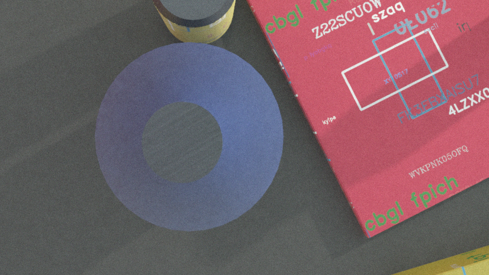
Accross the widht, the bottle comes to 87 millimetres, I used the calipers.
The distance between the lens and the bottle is 299 millimetres.
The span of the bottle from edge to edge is 87 millimetres.
